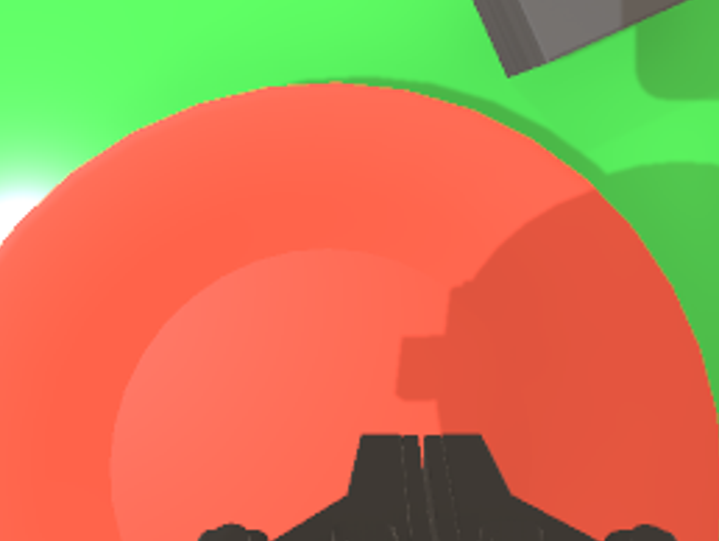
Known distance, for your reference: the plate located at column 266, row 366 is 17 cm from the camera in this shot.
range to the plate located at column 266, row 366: 17 cm
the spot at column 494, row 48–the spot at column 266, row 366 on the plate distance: 8.1 cm
